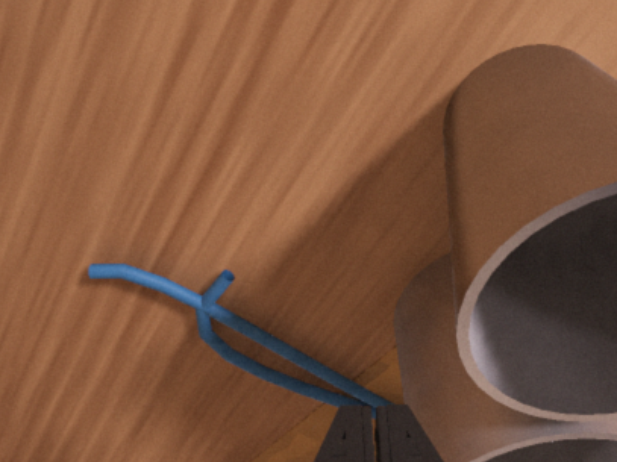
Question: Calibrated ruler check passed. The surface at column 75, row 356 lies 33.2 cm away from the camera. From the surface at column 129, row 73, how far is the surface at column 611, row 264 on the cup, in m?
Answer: 0.186

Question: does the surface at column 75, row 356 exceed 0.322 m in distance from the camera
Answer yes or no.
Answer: yes

